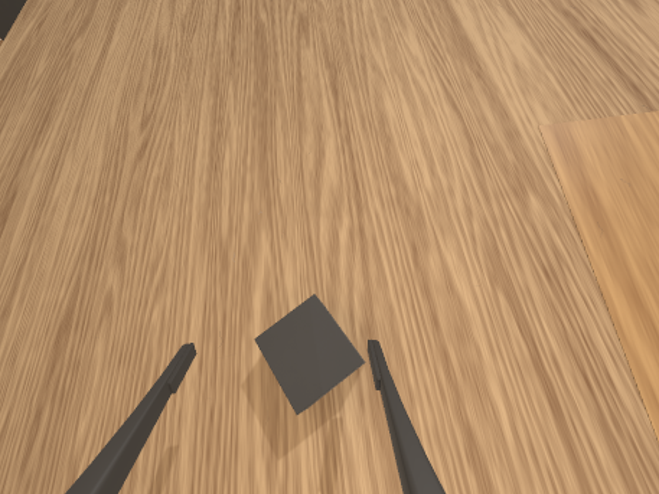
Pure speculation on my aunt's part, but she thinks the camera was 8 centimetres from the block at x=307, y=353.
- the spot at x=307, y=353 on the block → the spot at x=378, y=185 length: 13 centimetres
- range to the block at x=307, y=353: 15 centimetres
